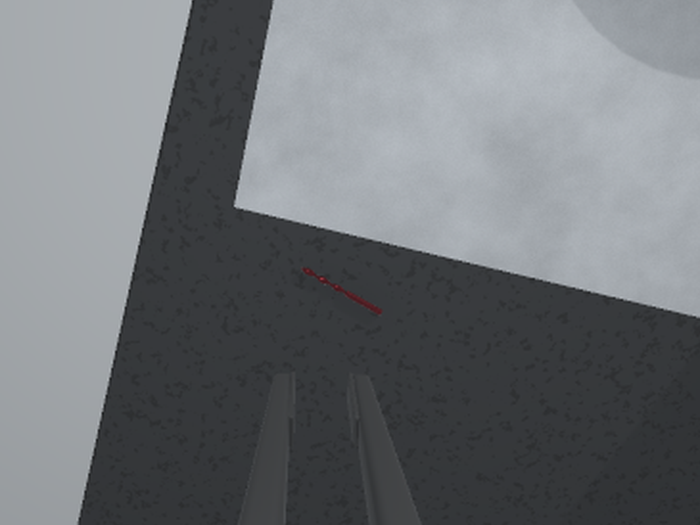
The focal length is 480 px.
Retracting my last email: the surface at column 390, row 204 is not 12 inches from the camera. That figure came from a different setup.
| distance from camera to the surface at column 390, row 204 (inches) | 10 |
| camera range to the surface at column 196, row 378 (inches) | 11 |
